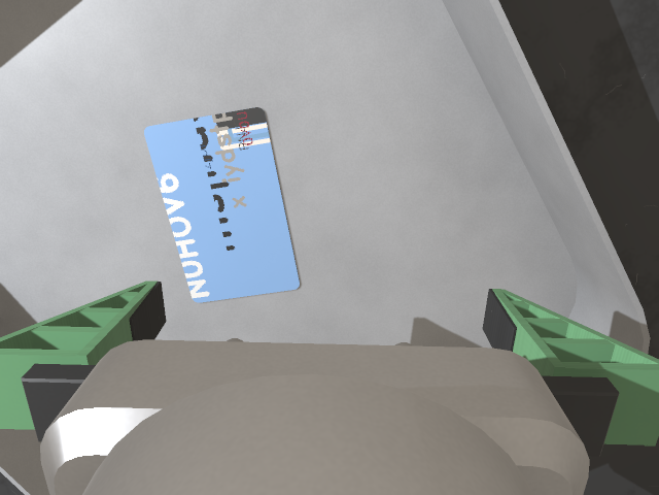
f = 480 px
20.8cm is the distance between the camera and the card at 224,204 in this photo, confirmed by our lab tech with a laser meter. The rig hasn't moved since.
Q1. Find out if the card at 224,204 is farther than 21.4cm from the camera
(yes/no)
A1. No

